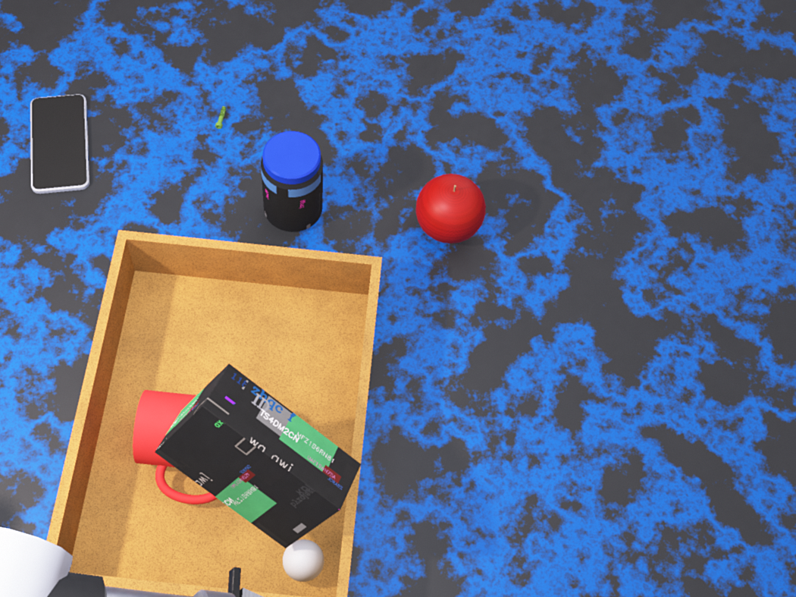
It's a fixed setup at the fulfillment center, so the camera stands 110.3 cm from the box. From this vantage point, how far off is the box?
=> The camera is 110.3 cm from the box.
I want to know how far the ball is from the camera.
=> Depth: 118.4 cm.
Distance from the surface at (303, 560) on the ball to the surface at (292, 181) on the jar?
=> It comes to 42.8 cm.
